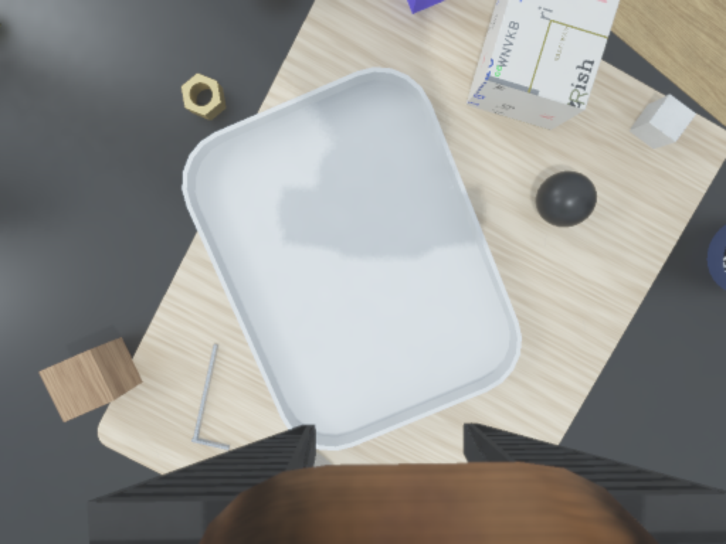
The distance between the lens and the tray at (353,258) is 0.323 metres.
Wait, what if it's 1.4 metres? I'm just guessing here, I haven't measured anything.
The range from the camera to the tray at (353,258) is 0.323 metres.
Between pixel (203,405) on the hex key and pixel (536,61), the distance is 0.337 metres.
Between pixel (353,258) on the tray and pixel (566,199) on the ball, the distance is 0.153 metres.
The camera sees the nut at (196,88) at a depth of 0.311 metres.
